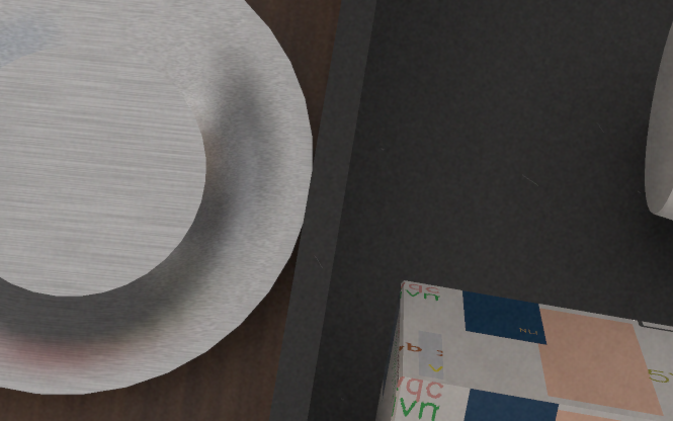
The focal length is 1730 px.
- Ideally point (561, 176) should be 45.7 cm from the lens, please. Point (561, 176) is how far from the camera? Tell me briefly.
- About 52.1 cm from the camera.
